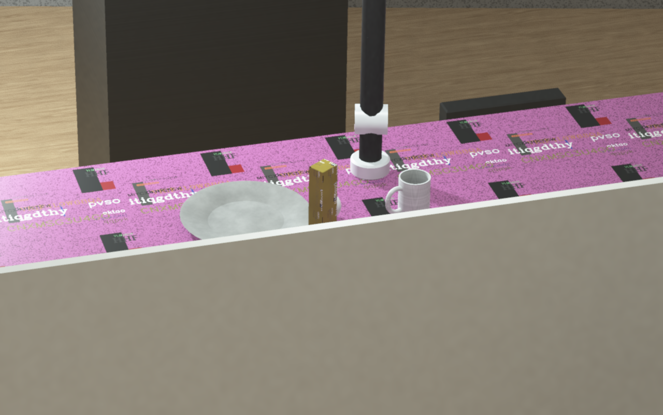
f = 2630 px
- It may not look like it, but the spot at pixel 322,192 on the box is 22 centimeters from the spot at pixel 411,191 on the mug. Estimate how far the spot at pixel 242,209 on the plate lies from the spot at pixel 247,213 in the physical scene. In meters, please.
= 0.02
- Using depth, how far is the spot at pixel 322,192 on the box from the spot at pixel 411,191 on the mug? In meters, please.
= 0.22
